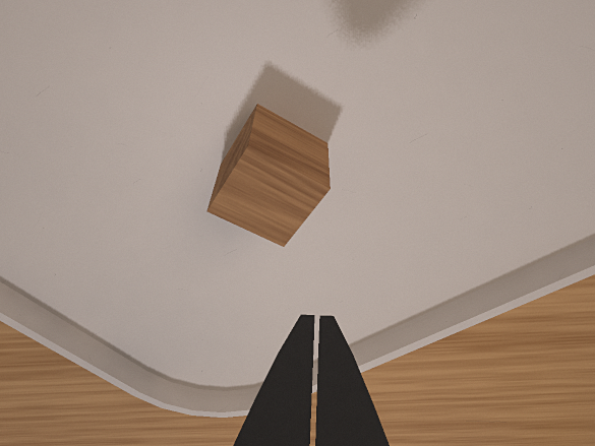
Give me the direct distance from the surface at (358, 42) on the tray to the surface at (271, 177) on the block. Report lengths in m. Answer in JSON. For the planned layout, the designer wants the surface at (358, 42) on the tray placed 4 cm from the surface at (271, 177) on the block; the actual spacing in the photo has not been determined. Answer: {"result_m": 0.049}
